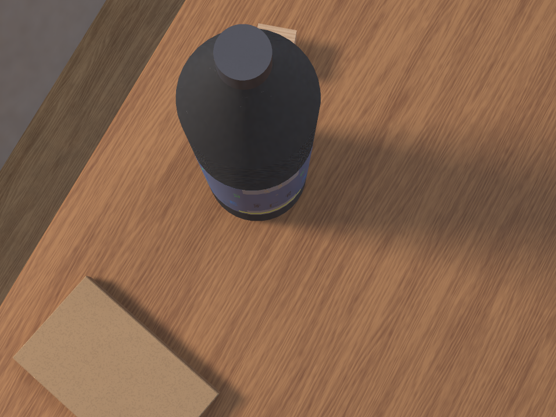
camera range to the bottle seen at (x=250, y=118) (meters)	0.44
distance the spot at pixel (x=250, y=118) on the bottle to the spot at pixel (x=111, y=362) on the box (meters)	0.31
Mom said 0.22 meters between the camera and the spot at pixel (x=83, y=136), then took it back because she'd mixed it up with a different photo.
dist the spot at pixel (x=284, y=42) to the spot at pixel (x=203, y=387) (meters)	0.32
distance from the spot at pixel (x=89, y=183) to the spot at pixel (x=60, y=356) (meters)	0.15
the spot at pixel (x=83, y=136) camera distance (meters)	1.46
